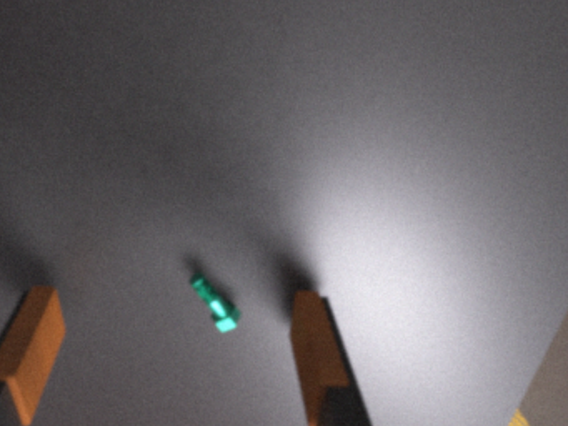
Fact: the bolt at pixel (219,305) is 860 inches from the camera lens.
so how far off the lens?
That 860 inches doesn't fit this picture. I'd estimate 5.6 inches.

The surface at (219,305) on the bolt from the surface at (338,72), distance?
3.3 inches

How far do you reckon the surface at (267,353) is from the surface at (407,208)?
3.1 inches

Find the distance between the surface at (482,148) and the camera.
5.2 inches

